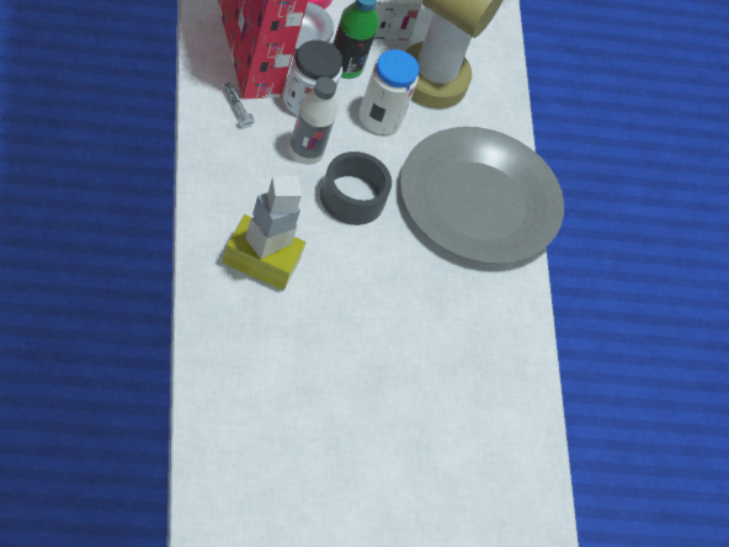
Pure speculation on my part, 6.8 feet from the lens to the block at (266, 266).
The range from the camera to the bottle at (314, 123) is 9.2 feet.
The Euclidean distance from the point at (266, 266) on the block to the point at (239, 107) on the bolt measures 1 foot.
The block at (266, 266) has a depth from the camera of 8.9 feet.
